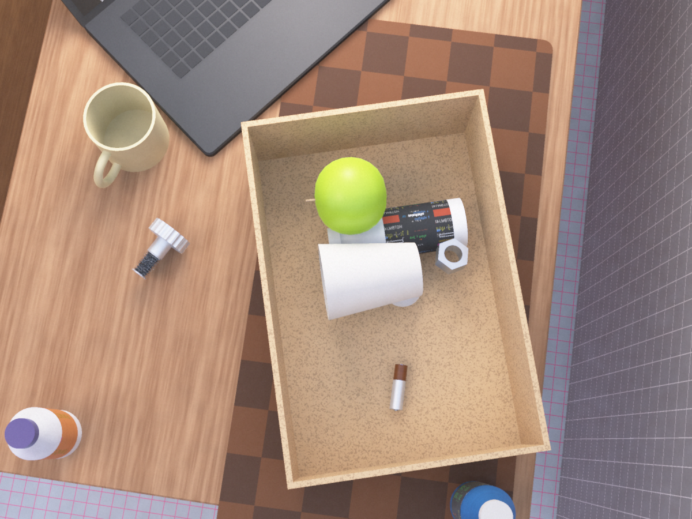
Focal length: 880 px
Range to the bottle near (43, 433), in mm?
~892 mm
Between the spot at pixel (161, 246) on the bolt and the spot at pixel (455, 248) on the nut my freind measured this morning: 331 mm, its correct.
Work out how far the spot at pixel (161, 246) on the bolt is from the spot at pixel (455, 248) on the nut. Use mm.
331 mm
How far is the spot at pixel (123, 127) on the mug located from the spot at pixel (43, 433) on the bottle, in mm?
~375 mm
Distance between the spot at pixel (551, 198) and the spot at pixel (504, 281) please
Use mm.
~157 mm
